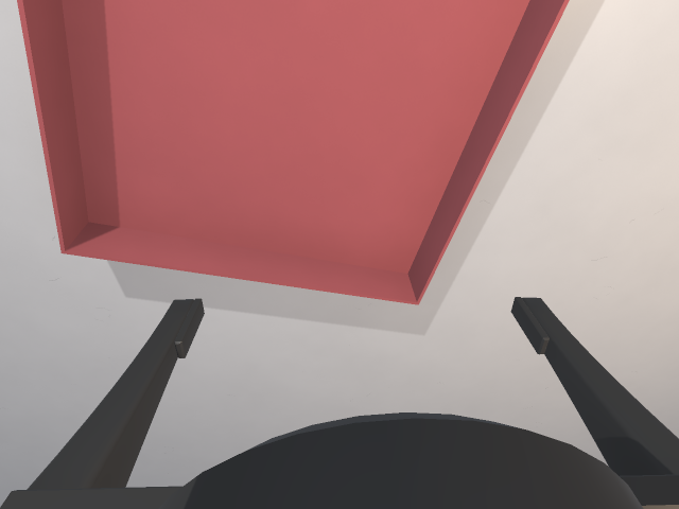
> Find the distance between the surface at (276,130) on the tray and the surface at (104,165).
10.4 cm
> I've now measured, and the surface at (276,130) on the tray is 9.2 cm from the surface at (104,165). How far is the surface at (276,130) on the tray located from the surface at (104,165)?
9.2 cm
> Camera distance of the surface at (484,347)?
32.6 cm
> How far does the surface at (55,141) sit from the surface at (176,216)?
6.7 cm
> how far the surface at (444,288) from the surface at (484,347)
7.9 cm
